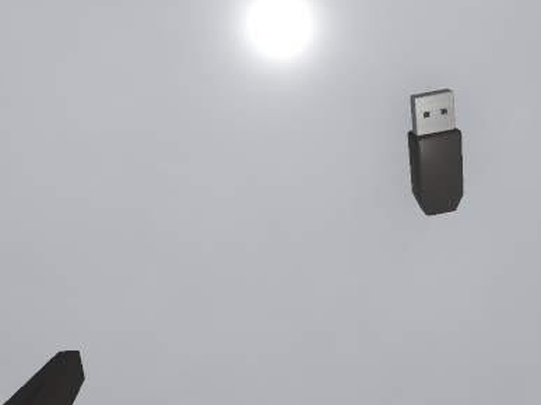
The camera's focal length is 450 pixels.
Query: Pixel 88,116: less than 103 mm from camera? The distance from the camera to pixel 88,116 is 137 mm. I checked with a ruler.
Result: Nope
